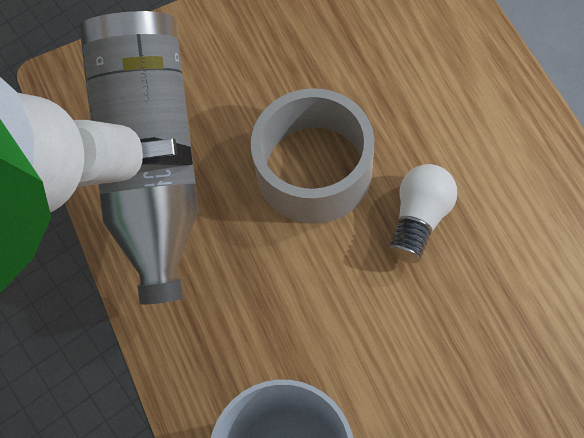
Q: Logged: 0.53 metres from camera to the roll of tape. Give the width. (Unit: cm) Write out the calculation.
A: Depth ≈ 53.0 cm (given)
Opposite edges: (252, 156), (373, 156)
Span in the image = 373 - 252 = 121 px
Focal length ≈ 850 px
Real span = depth × span in the image / focal length = 53.0 × 121 / 850 = 7.5 cm
